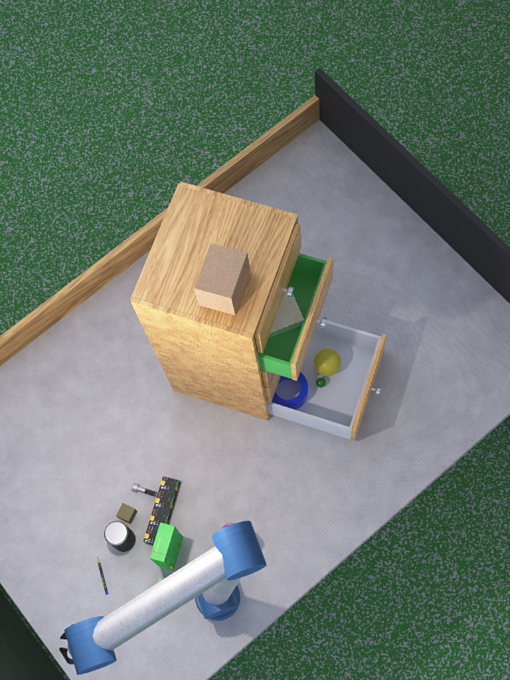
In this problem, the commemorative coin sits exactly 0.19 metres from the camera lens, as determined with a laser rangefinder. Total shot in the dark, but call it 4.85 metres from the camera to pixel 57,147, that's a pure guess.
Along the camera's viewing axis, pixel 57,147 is 4.07 metres out.
